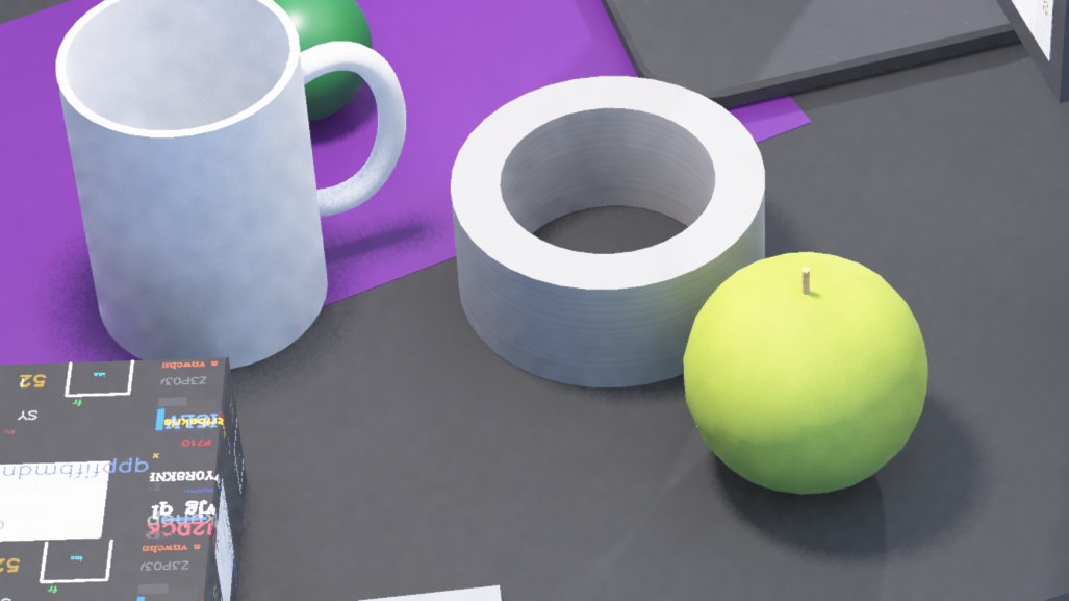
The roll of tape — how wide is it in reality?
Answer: About 11 centimeters.
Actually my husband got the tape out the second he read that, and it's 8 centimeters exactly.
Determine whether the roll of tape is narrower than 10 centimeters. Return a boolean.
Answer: true
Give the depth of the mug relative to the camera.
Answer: The depth is 90 centimeters.
